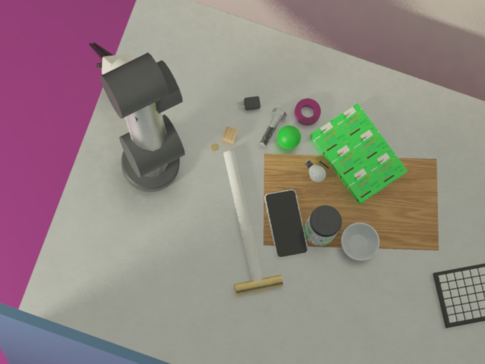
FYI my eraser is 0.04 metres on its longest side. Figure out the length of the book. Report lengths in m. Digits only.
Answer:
0.2
